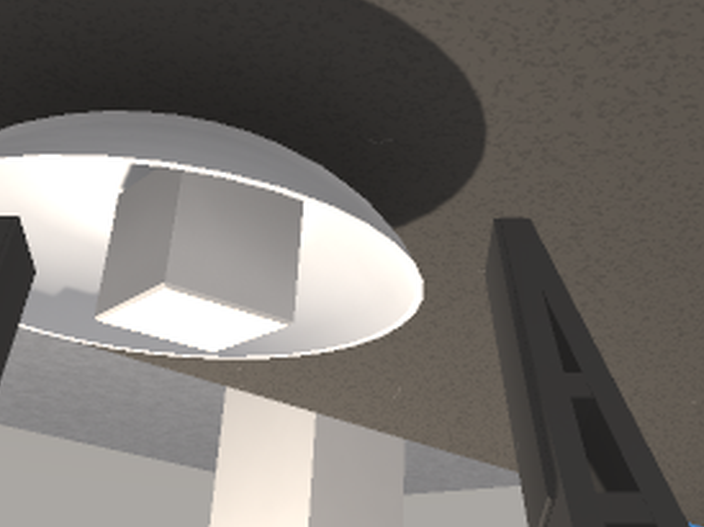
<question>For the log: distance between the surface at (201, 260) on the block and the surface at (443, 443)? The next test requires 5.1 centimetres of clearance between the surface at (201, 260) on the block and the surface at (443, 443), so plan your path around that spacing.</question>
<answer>~49.8 centimetres</answer>
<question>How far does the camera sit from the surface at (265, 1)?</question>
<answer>~24.1 centimetres</answer>
